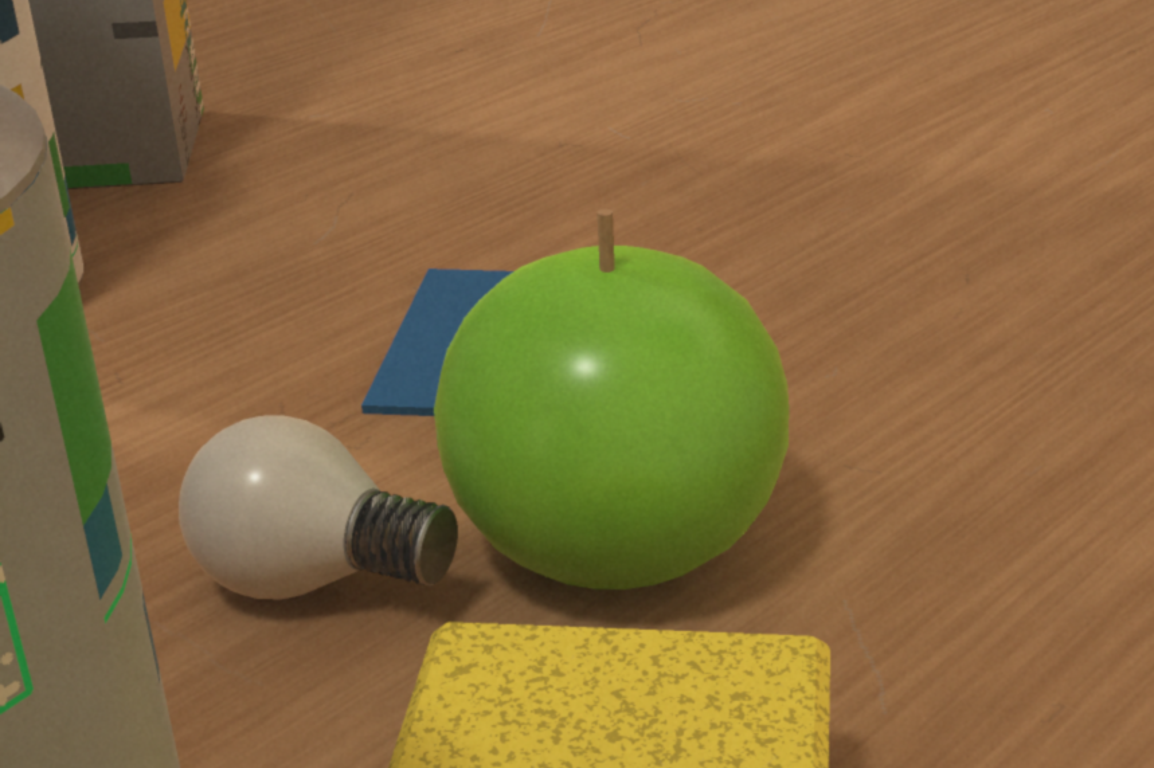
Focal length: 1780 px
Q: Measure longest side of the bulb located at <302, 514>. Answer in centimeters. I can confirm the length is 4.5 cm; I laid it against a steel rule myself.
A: 4.5 cm
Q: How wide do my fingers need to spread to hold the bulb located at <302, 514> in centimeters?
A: 2.7 cm
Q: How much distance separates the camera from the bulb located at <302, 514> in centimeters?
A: 29.2 cm
